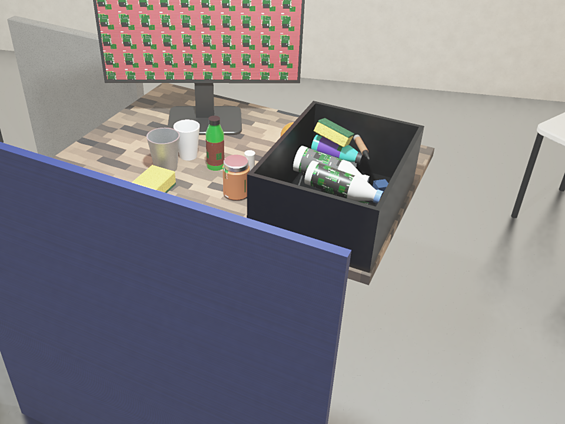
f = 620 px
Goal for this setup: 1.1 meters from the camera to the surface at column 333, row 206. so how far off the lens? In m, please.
Looks like 1.31 meters.
